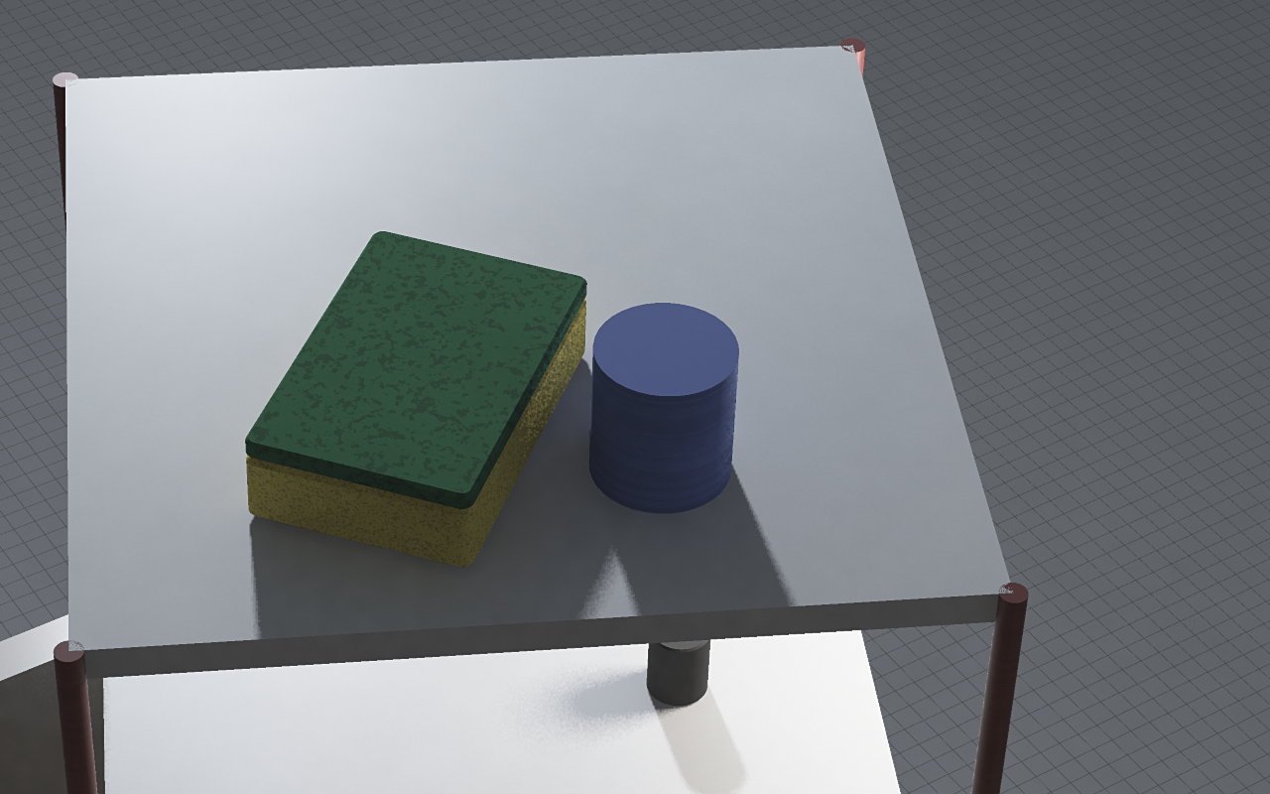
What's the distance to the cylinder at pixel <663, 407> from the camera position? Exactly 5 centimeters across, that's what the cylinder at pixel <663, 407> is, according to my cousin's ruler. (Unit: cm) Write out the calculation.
Actual size = 5.0 cm (your figure)
Edge pixels: (591, 405), (734, 410)
Size in pixels = sqrt((734 - 591)^2 + (410 - 405)^2) = 143 px
Focal length: about 3590 px
Distance = focal length * actual size / size in pixels = 3590 * 5.0 / 143 = 125.5 cm
